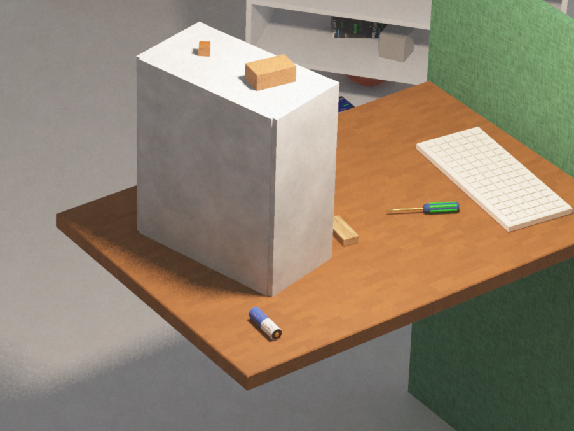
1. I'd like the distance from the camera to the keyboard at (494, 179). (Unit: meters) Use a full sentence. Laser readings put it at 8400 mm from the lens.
The keyboard at (494, 179) has a depth from the camera of 8.4 m.
